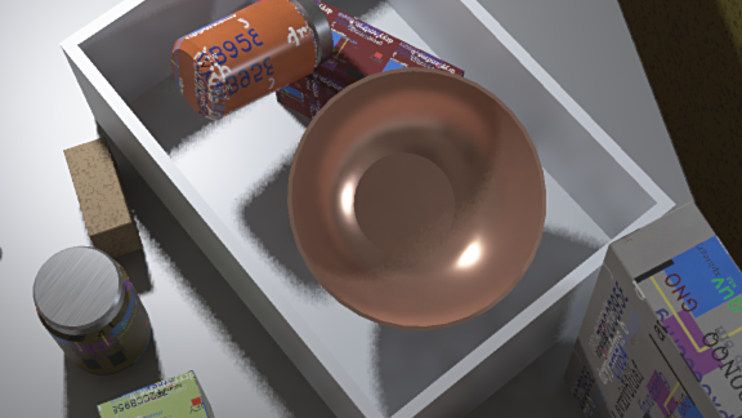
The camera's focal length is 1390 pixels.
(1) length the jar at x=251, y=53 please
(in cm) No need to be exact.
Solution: 12
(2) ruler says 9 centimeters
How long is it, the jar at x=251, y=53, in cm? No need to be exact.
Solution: 9
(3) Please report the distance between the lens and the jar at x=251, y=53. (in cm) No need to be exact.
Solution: 75
